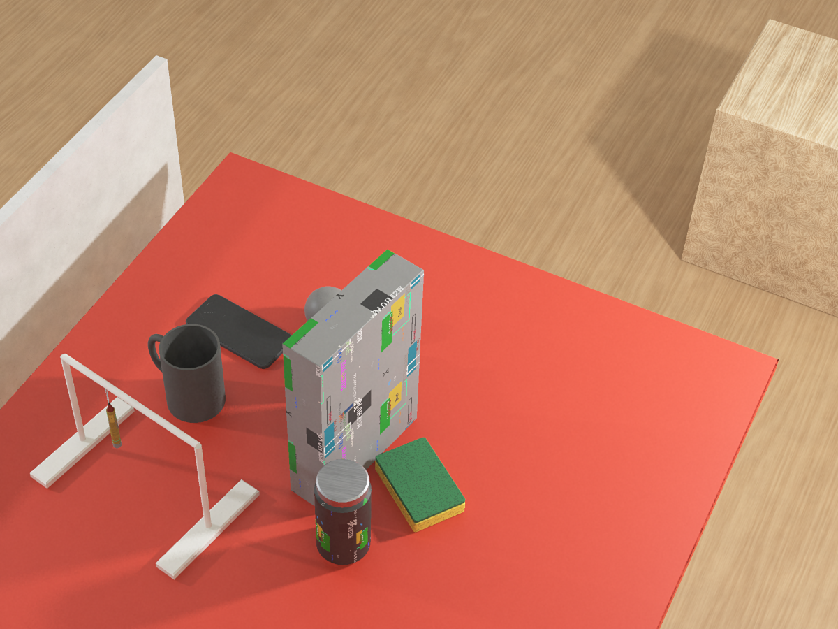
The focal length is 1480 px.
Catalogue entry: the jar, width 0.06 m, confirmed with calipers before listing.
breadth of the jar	0.06 m.
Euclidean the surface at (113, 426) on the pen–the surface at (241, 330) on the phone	0.27 m.
